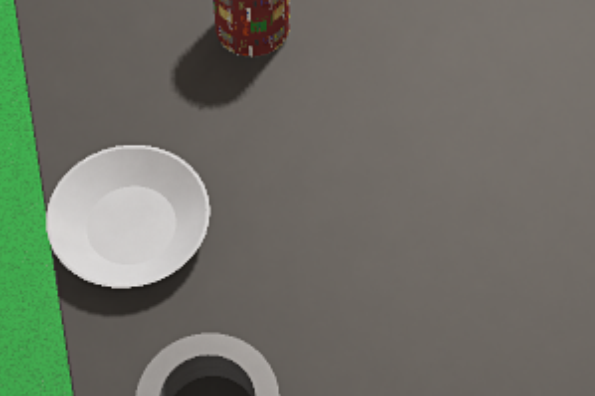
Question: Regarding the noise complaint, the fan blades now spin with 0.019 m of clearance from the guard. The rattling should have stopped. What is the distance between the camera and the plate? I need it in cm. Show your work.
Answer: Real size ≈ 14.3 cm
Endpoints: (46, 216), (207, 216)
Apparent size = 207 - 46 = 161 px
Focal length ≈ 1070 px
Distance = focal length * real size / apparent size = 1070 * 14.3 / 161 = 95.0 cm
